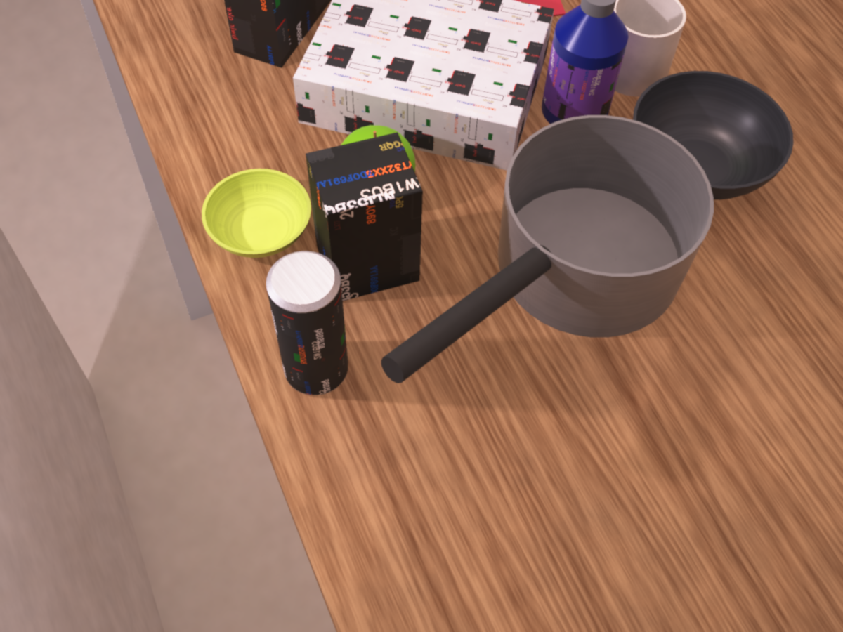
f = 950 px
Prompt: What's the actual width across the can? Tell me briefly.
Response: It measures about 51 mm.

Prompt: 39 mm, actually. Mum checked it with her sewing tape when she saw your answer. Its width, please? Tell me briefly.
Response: That's given as 39 mm.

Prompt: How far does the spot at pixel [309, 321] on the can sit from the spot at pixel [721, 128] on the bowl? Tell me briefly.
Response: I get 374 mm.

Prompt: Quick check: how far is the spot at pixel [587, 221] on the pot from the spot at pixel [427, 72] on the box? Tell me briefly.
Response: 157 mm

